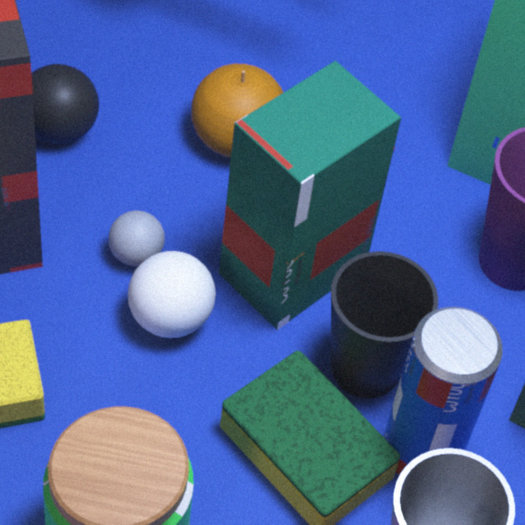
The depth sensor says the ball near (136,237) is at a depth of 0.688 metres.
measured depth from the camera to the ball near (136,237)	0.688 metres
